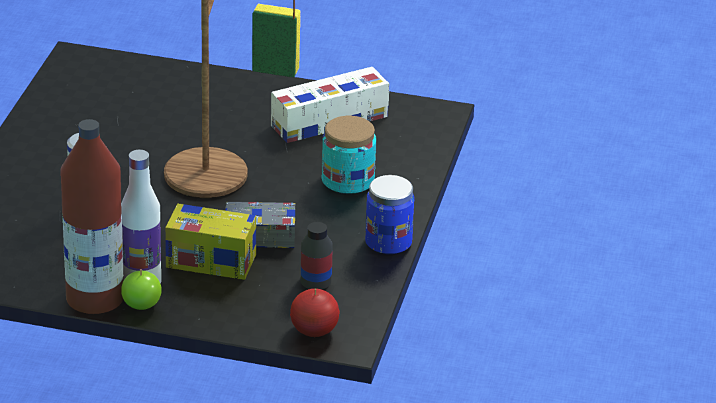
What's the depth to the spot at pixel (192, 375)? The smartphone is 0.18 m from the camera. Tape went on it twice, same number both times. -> About 4.94 m
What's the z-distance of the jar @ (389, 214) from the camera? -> About 3.85 m
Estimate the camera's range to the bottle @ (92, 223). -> About 3.66 m
